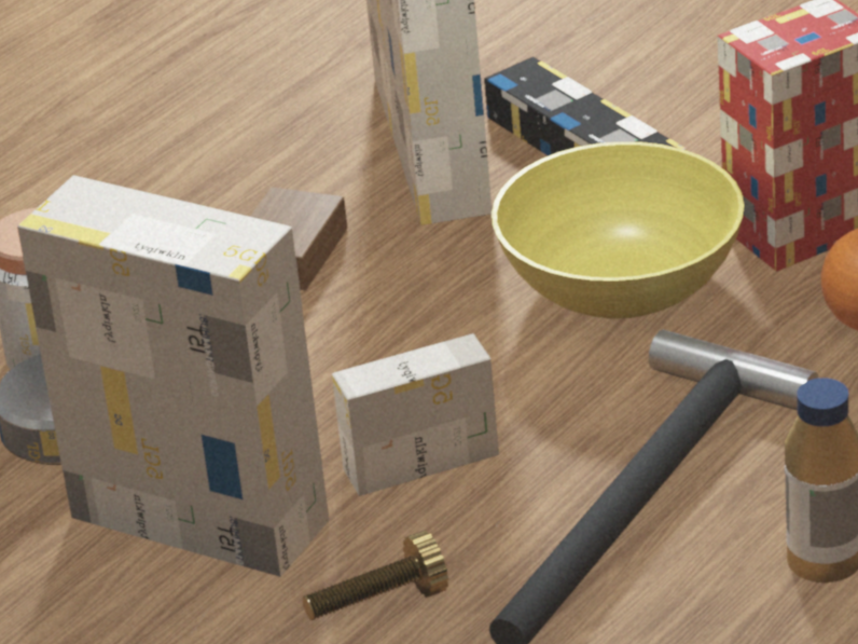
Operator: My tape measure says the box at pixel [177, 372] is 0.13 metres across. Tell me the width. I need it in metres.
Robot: 0.13
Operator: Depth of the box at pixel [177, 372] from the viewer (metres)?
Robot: 1.48
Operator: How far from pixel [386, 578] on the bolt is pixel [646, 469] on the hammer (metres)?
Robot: 0.14
